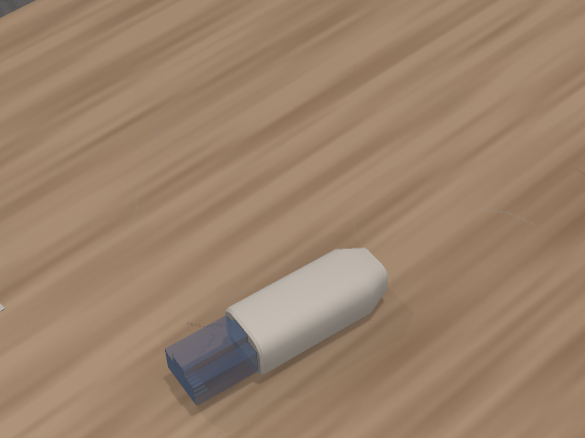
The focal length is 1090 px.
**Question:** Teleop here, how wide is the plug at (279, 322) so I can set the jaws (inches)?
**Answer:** 0.6 in

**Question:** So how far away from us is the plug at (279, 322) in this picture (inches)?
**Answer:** 8.7 in

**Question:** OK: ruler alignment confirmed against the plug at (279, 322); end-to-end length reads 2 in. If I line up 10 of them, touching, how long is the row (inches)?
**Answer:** 20 in

